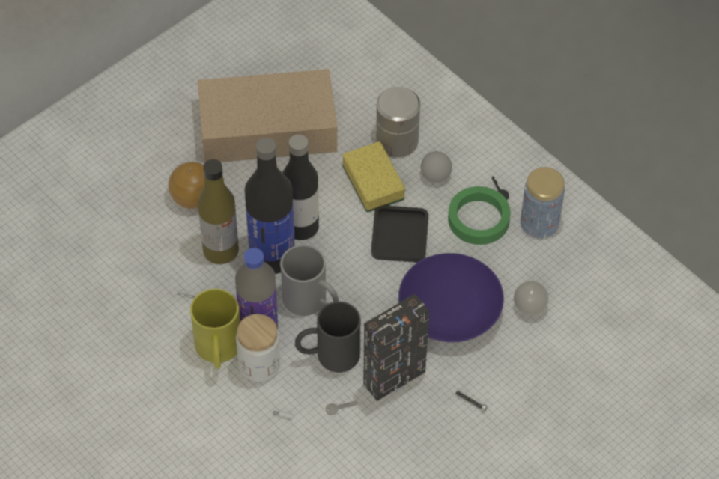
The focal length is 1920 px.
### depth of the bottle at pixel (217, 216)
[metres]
Roughly 3.05 m.

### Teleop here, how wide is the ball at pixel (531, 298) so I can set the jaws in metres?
It's about 0.06 m across.

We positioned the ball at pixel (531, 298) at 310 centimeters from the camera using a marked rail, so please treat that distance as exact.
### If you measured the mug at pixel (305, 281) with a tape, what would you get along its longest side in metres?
0.12 m.

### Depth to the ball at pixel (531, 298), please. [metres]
That's 3.1 m.

